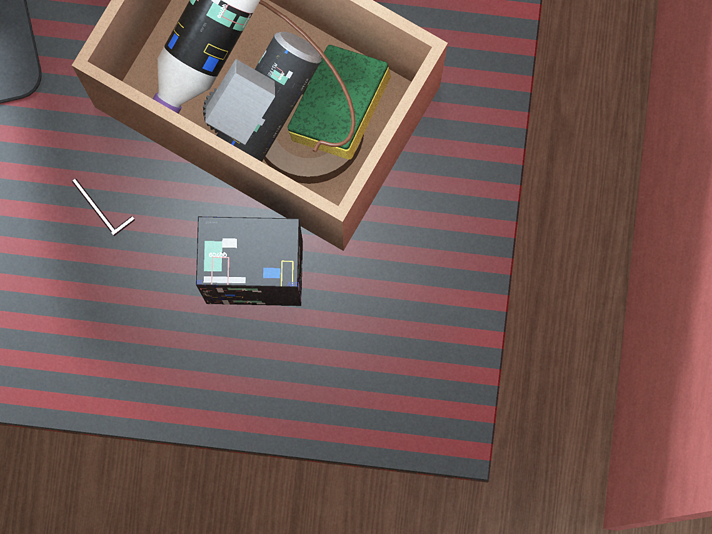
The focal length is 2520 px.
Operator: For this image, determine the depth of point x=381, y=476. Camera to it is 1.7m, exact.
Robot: 1.7m
